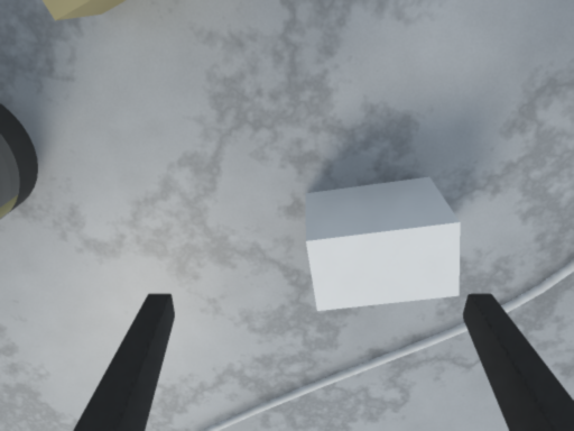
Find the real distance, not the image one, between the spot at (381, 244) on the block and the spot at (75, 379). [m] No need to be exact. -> 0.2
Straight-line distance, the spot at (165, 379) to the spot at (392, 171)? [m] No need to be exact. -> 0.17
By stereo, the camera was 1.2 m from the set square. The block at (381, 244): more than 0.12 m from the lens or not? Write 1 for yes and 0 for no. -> 1
